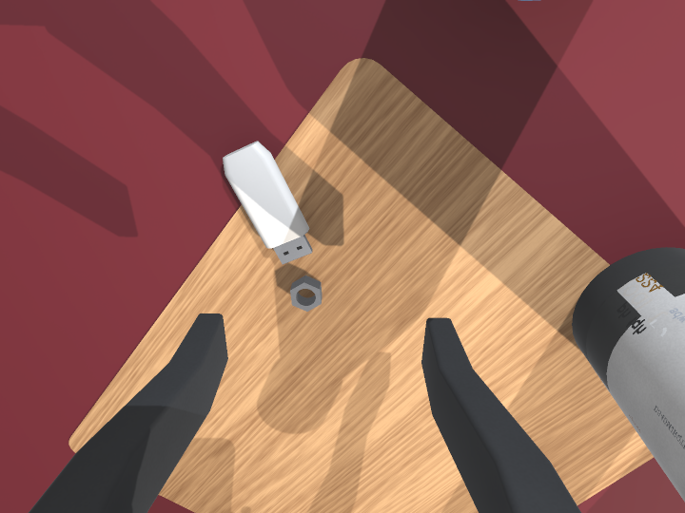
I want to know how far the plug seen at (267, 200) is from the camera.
About 18.4 centimeters
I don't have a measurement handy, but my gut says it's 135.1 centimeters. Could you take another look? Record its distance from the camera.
About 18.4 centimeters
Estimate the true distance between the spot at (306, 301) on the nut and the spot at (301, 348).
About 2.9 centimeters
